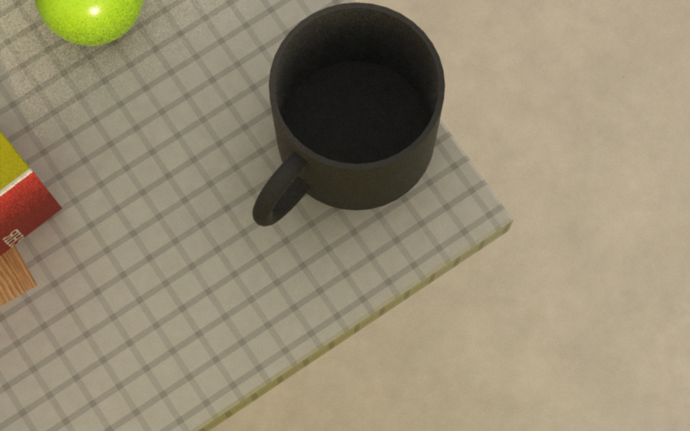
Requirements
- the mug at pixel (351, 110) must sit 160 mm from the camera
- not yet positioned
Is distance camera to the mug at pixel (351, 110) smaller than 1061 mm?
Yes.
